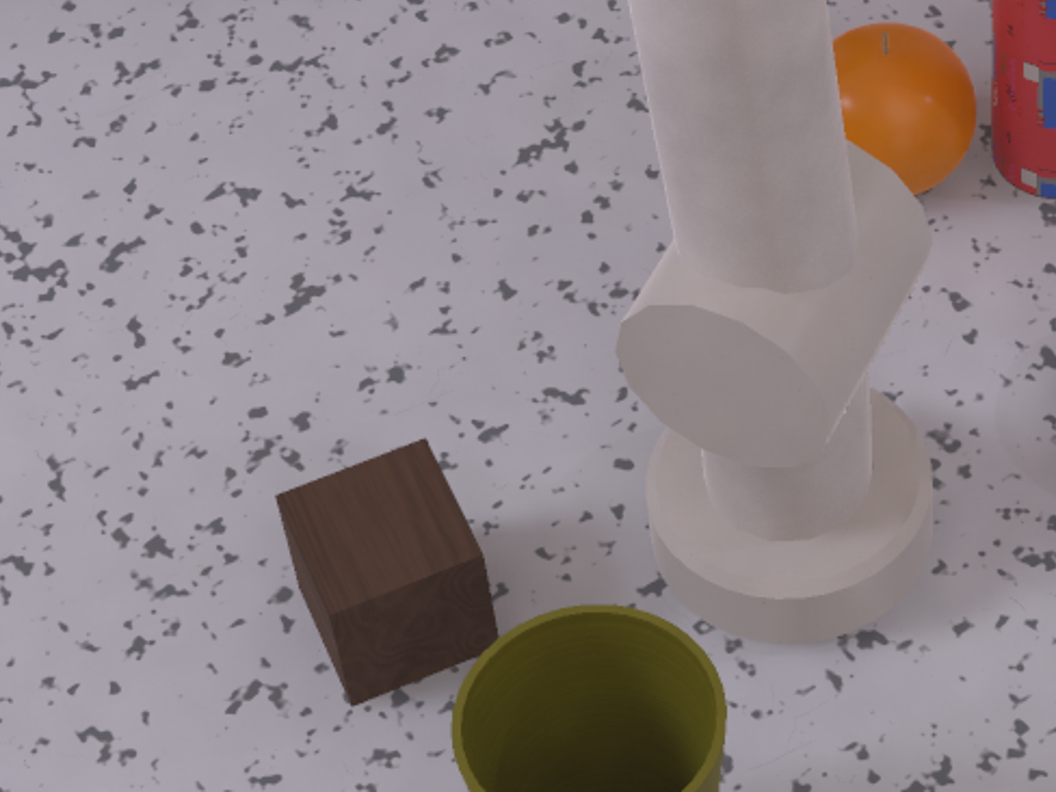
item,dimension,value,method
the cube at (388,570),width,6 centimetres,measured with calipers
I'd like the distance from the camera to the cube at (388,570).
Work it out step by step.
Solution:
Physical size ~ 6.0 cm (from the question)
Opposite edges: (307, 603), (474, 536)
Size in the image = sqrt((474 - 307)**2 + (603 - 536)**2) = 180 px
Focal length ~ 3330 px
Depth = focal length * physical size / size in the image = 3330 * 6.0 / 180 = 111.0 cm
